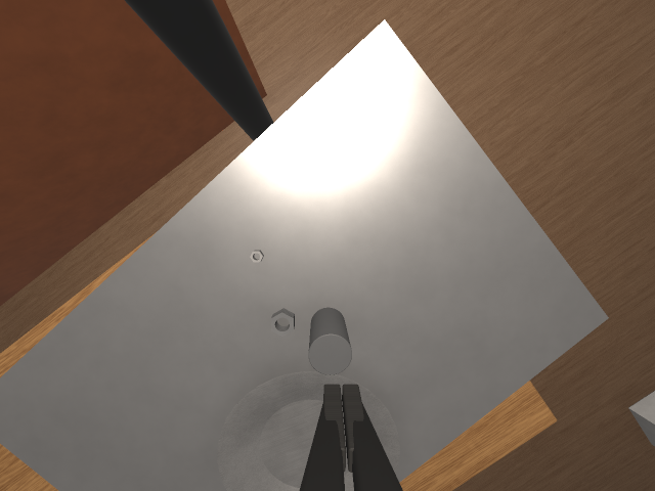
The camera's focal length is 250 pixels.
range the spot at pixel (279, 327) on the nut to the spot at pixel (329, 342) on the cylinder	8 cm.
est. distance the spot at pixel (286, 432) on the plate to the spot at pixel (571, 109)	134 cm.
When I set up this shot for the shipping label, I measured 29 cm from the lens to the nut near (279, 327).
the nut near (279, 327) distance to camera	29 cm.
